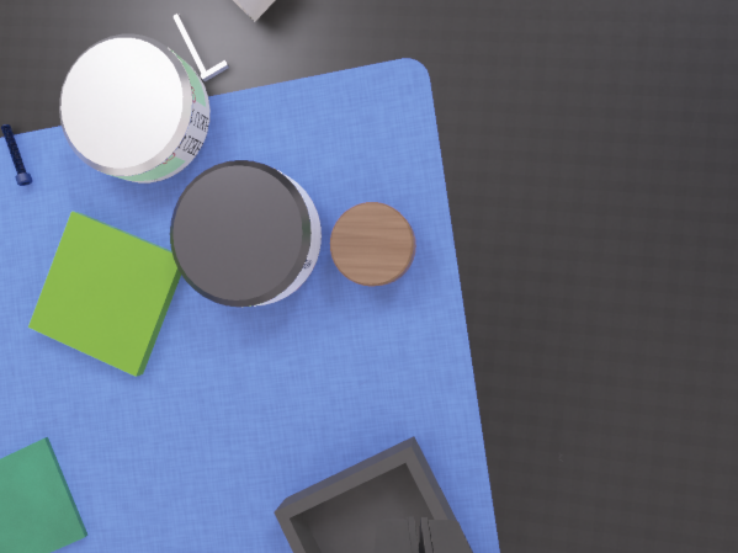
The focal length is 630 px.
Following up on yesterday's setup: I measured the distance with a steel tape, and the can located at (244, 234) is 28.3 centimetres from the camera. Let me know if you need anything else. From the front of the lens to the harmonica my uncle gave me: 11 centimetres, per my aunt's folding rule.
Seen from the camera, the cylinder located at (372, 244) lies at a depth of 28.5 centimetres.
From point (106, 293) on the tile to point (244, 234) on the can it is 8.6 centimetres.
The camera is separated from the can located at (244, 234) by 28.3 centimetres.
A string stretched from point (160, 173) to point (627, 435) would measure 24.8 centimetres.
